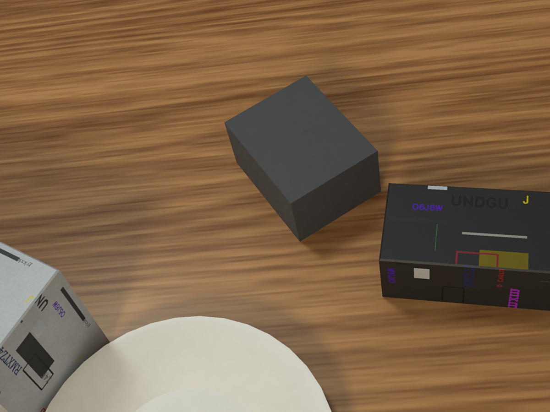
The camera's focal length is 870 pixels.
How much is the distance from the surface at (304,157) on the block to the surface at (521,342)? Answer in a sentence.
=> Taking depth into account, the surface at (304,157) on the block and the surface at (521,342) are 0.14 meters apart.
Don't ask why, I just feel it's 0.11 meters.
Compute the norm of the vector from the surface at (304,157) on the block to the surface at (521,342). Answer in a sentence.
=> The Euclidean distance from the surface at (304,157) on the block to the surface at (521,342) measures 0.14 meters.
